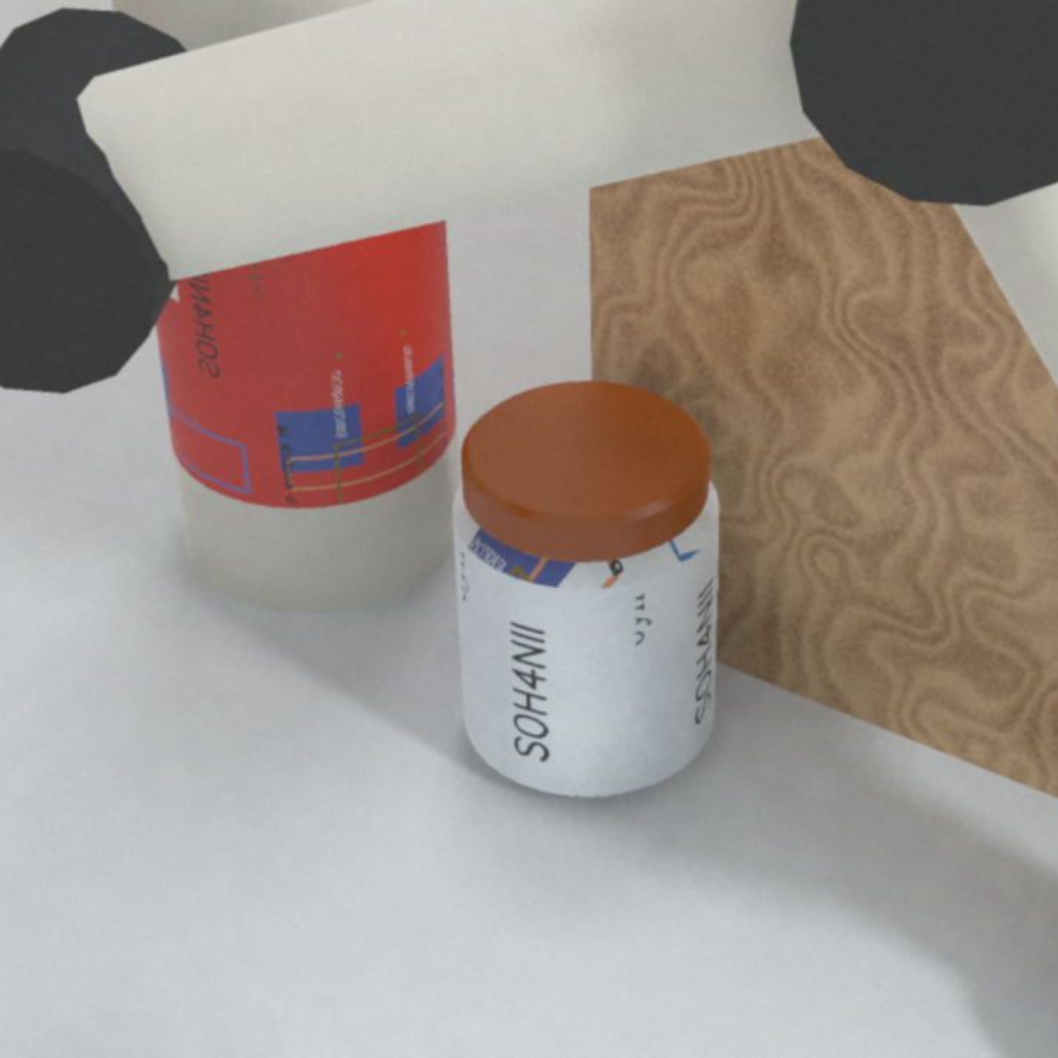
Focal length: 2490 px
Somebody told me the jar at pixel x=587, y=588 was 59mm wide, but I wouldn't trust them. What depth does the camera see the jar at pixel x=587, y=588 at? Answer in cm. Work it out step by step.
Actual span ≈ 6.9 cm
Opposite edges: (457, 589), (716, 589)
Apparent span = 716 - 457 = 259 px
Depth = focal length × actual span / apparent span = 2490 × 6.9 / 259 = 66.3 cm
